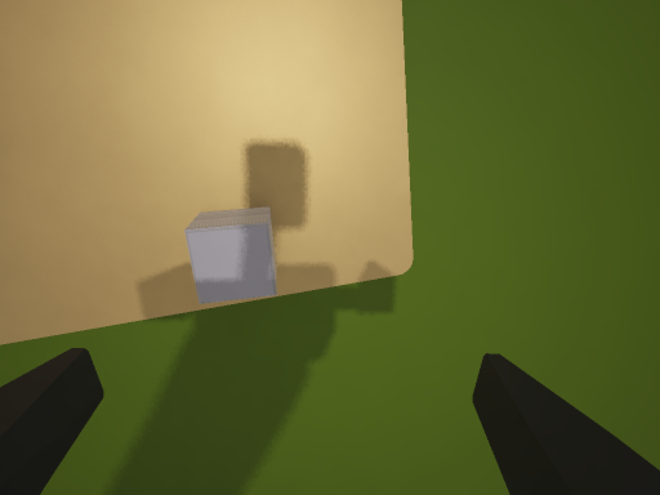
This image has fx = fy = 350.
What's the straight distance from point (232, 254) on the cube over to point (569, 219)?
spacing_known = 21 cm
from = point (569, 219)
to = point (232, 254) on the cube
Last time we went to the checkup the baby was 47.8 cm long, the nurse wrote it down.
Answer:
You said it's 21 cm.
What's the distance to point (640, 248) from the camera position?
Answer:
Depth: 24.3 cm.
